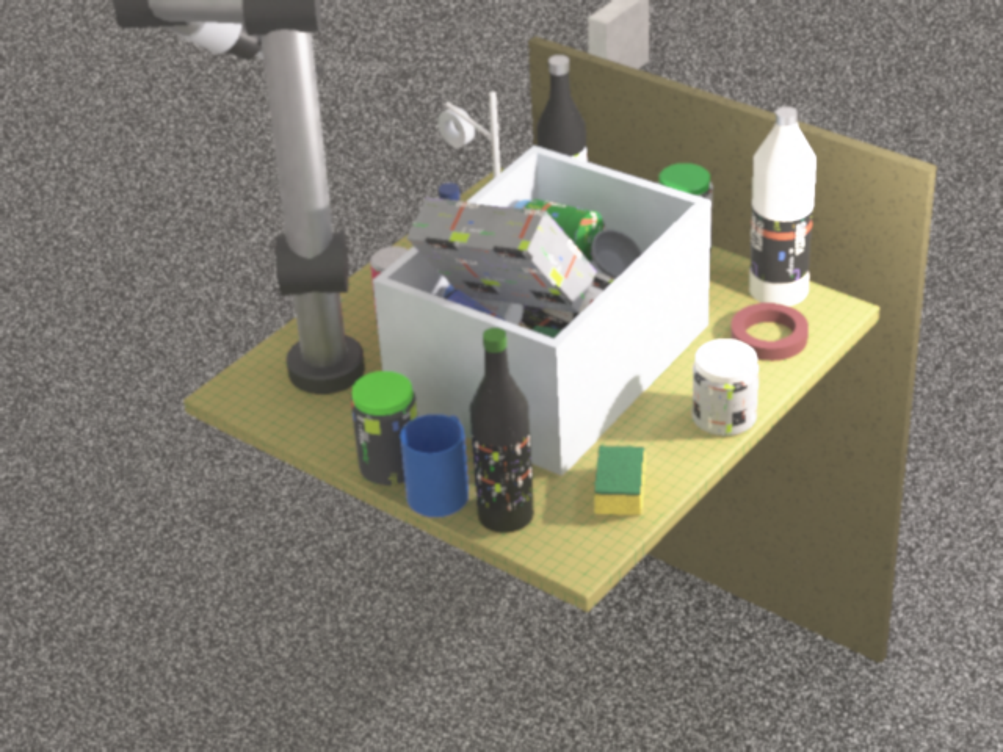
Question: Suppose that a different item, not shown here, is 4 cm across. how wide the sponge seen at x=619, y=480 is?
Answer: 6 cm or so.

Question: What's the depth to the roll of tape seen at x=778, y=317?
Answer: The camera is 296 cm from the roll of tape seen at x=778, y=317.

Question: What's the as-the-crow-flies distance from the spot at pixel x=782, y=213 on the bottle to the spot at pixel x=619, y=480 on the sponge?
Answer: Looks like 52 cm.

